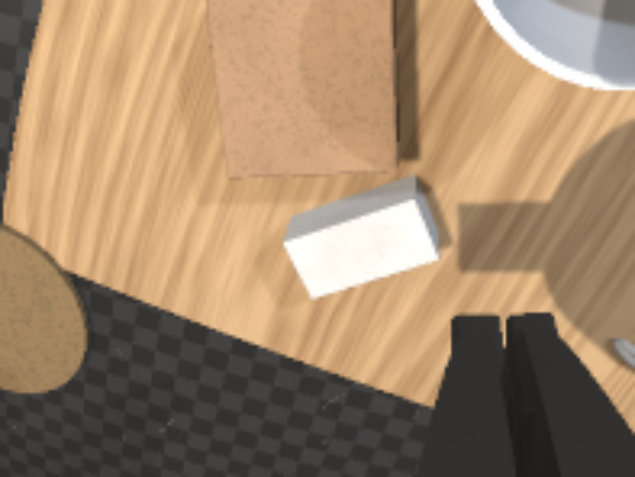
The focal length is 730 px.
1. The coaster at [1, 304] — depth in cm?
30.4 cm
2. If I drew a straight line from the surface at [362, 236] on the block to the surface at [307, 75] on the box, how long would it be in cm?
6 cm
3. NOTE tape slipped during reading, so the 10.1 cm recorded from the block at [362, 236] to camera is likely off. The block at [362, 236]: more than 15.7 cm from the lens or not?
yes
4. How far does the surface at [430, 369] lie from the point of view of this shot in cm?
29.7 cm
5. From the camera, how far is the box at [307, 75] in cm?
21.8 cm
